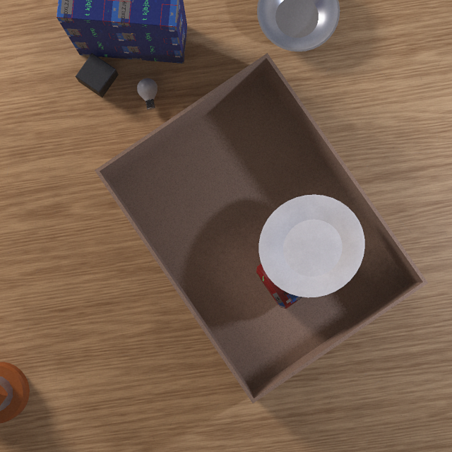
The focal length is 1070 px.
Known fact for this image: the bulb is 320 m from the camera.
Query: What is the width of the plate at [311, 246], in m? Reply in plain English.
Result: I'd estimate 0.15 m.
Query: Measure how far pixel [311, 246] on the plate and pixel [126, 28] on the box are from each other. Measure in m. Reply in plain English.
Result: Approximately 0.41 m.
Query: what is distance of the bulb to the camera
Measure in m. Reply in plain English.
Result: About 1.63 m, going by the photo. Is 320 m a typo?
